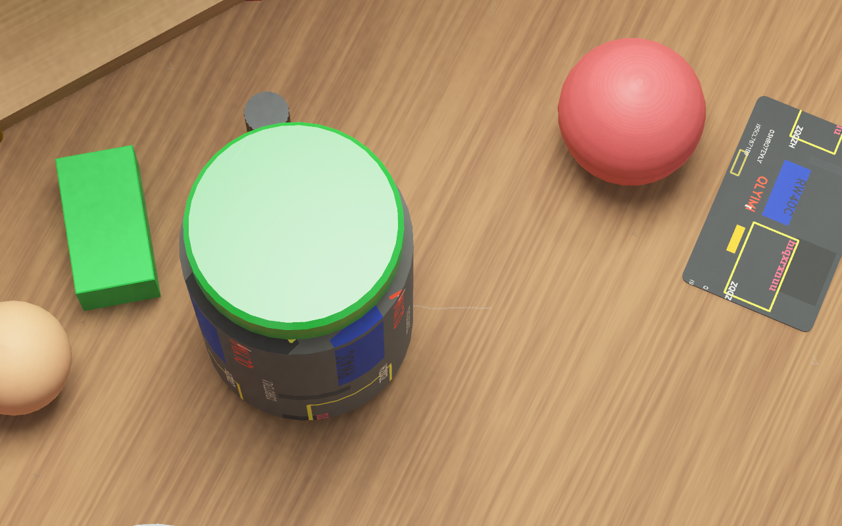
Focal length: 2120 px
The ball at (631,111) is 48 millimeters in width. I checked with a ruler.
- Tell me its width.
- 48 millimeters
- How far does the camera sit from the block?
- Approx. 695 millimeters
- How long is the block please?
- Approx. 51 millimeters
